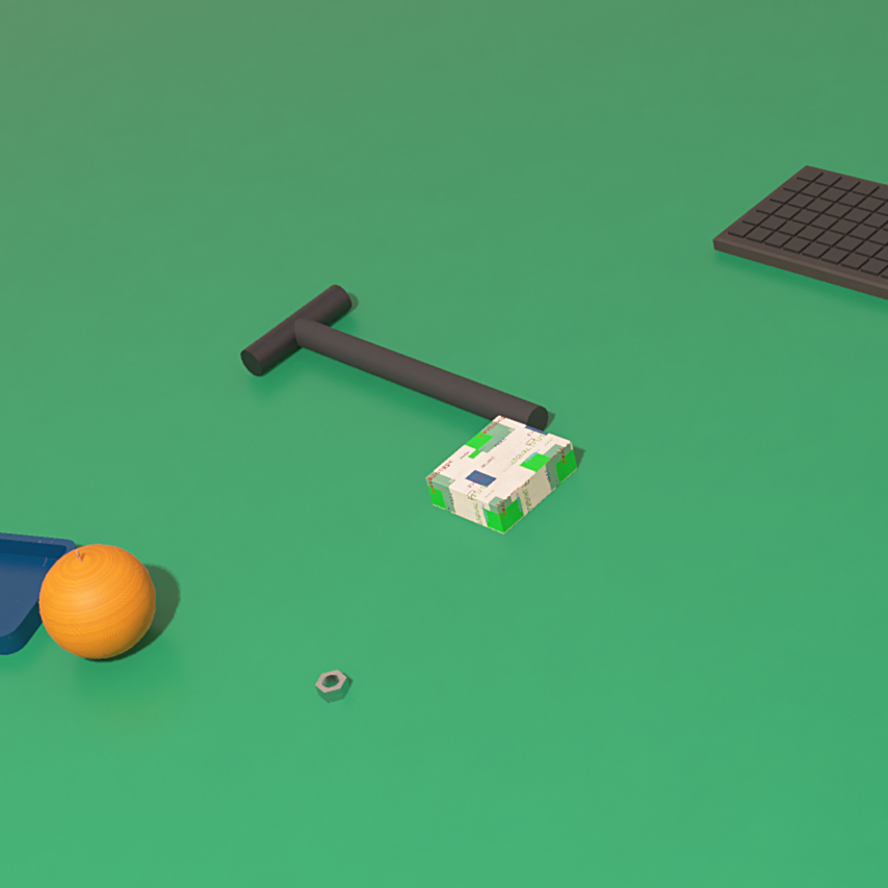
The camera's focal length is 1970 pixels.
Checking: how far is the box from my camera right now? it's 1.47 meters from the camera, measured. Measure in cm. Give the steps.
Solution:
Depth = 147.0 cm (given)
There's nothing to calculate: the depth is 147.0 cm.
